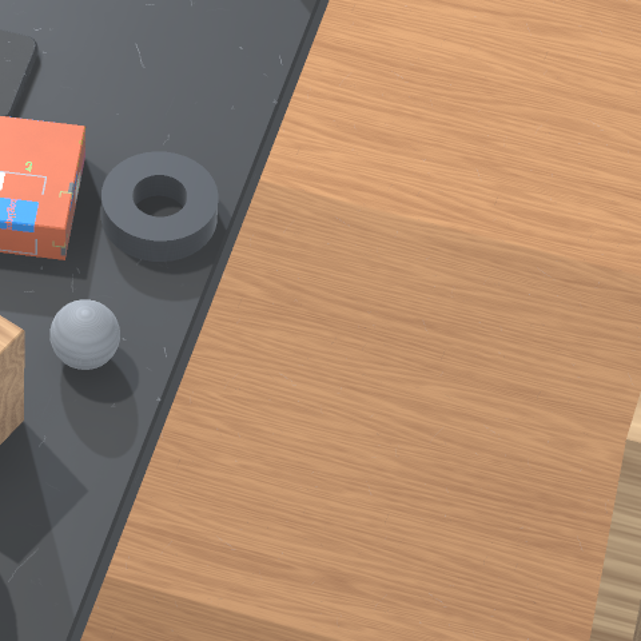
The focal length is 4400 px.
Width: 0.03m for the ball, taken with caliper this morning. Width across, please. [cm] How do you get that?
True span = 3.0 cm (given)
Answer: 3.0 cm
